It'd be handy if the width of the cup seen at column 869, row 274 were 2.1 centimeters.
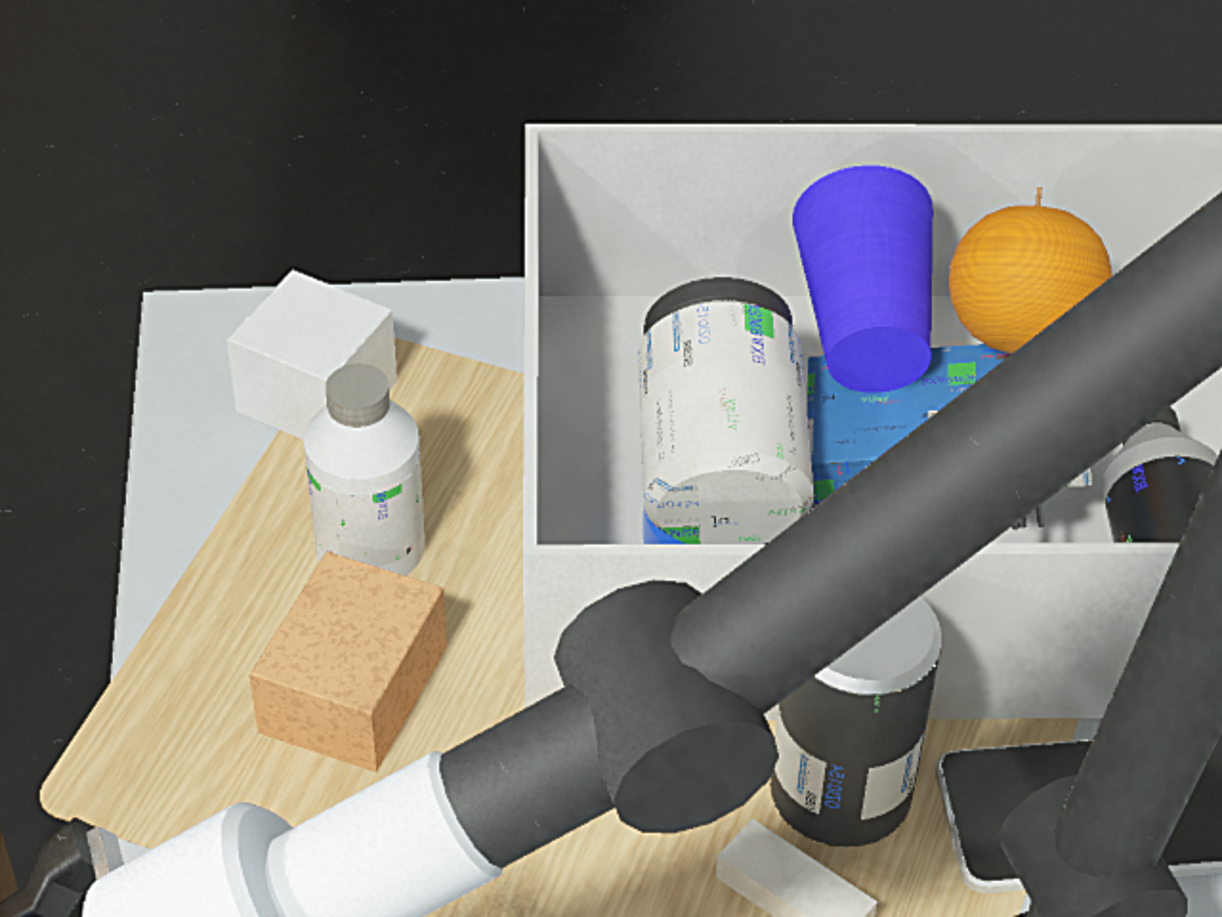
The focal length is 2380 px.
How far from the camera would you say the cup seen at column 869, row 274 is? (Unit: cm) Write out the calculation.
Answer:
Actual span ~ 6.2 cm
Endpoints: (806, 278), (930, 278)
Span in the image = 930 - 806 = 124 px
Depth = focal length * actual span / span in the image = 2380 * 6.2 / 124 = 119.0 cm
